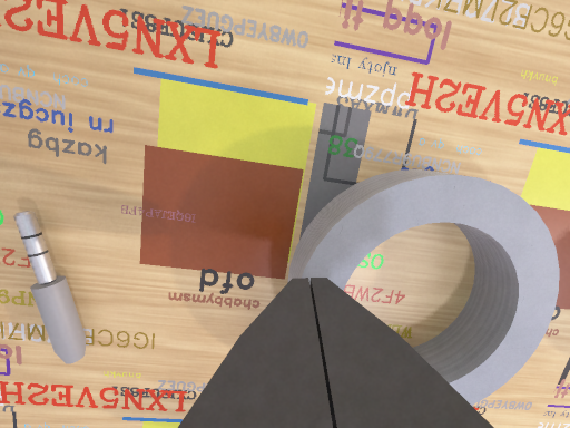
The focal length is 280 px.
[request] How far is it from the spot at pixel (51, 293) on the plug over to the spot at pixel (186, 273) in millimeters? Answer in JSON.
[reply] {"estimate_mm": 51}
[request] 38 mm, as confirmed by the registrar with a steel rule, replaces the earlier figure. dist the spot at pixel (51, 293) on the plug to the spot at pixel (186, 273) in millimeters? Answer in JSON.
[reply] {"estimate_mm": 38}
